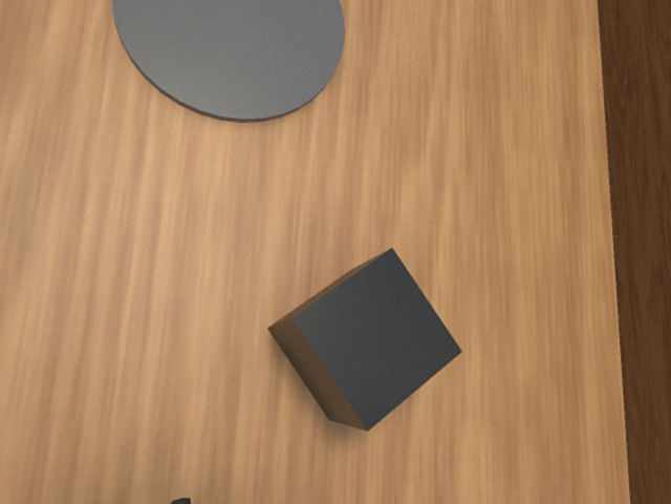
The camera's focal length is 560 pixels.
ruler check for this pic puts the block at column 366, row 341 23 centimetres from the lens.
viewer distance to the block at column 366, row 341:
23 centimetres
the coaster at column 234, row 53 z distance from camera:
29 centimetres
